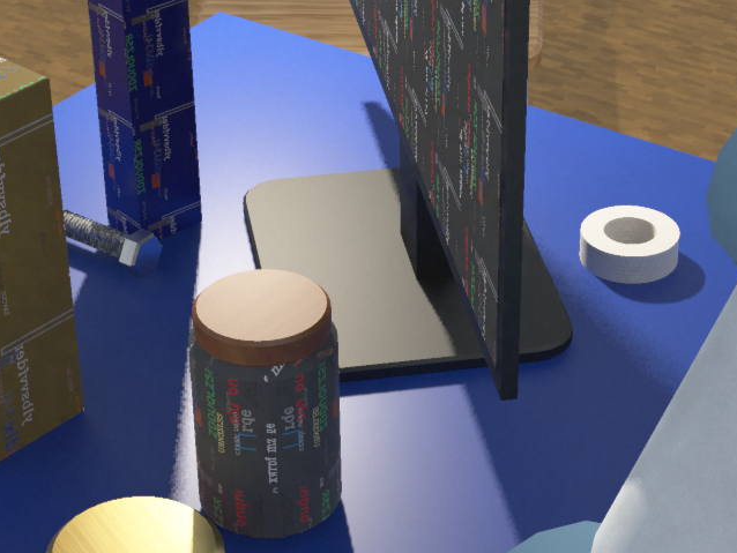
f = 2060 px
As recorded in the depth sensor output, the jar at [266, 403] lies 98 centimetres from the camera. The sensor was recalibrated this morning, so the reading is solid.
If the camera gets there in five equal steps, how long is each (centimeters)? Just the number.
19.6

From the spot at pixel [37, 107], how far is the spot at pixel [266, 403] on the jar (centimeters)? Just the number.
18.8

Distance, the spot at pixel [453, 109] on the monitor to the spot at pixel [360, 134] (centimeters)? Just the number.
40.6

